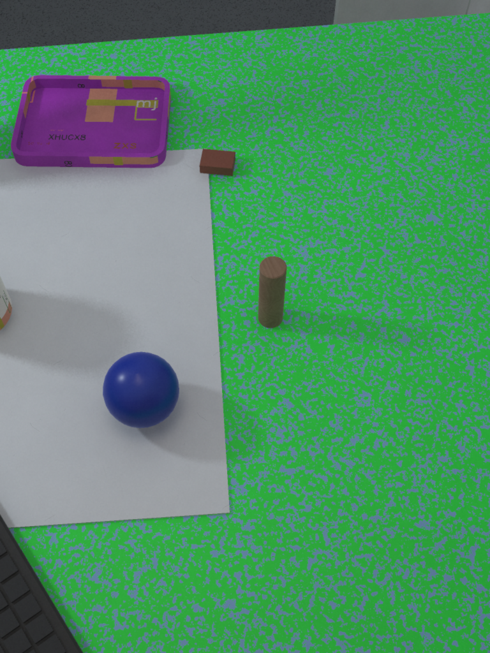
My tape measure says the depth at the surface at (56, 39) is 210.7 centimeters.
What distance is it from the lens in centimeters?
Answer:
210.7 cm.
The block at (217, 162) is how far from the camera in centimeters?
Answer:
90.6 cm.
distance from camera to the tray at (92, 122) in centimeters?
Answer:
95.2 cm.
